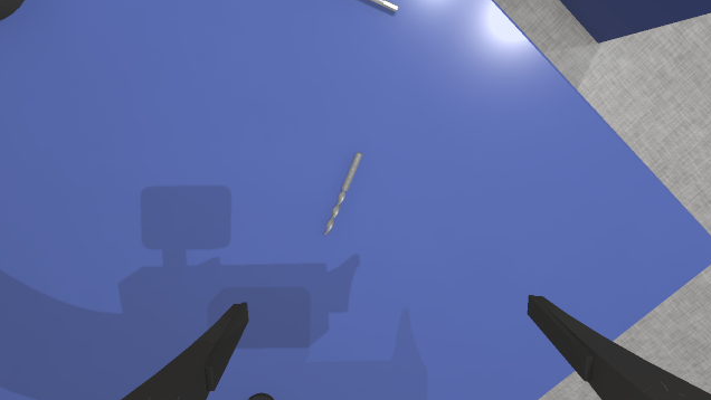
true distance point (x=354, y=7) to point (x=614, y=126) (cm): 92.9
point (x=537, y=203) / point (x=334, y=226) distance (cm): 15.1
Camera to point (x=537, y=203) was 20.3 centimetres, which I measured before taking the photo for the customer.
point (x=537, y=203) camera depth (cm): 20.3
